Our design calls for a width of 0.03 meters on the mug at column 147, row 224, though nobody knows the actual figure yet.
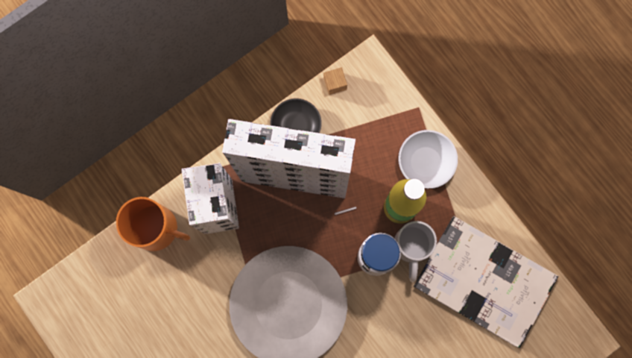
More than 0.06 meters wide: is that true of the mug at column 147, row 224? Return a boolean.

true

